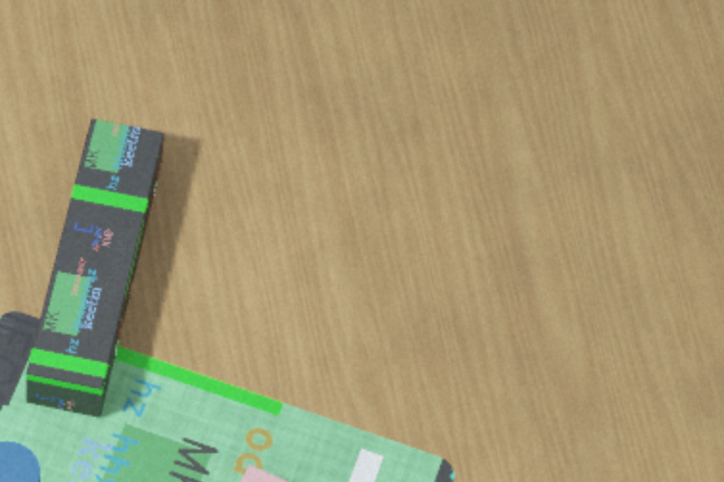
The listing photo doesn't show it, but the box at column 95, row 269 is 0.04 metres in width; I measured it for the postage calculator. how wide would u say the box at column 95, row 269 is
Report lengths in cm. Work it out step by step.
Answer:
Physical size = 4.0 cm (as stated)
There's nothing to calculate: the width is 4.0 cm.
